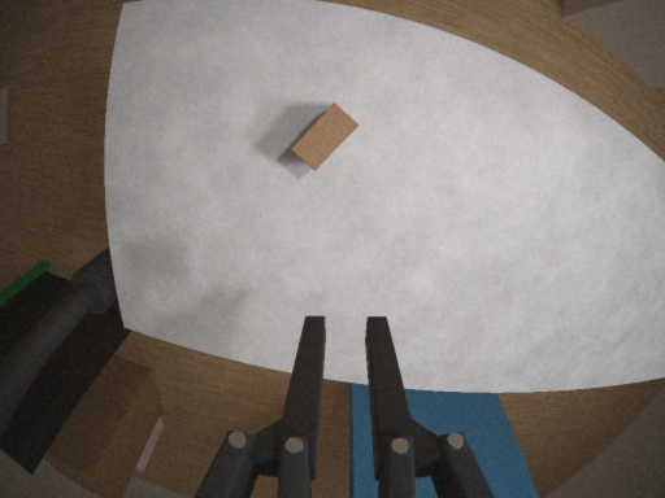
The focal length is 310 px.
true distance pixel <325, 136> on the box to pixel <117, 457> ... 200.1 centimetres
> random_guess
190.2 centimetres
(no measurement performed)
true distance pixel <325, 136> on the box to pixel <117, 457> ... 200.1 centimetres
